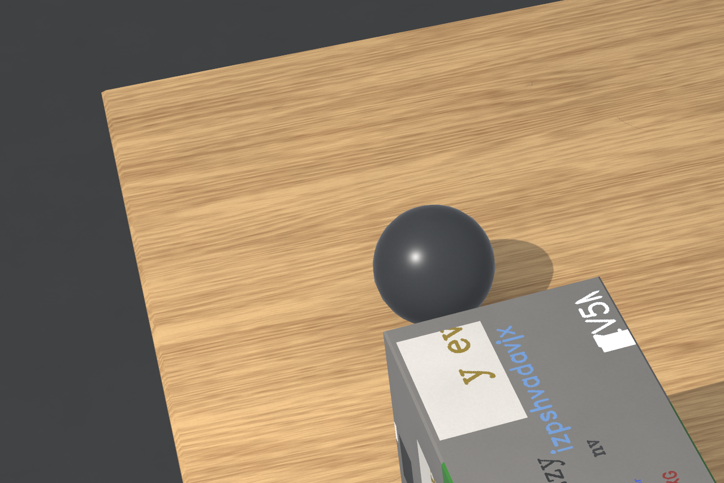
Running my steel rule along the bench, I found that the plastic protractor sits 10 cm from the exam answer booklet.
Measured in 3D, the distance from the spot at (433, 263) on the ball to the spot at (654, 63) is 19 cm.
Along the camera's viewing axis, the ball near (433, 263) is 85 cm out.
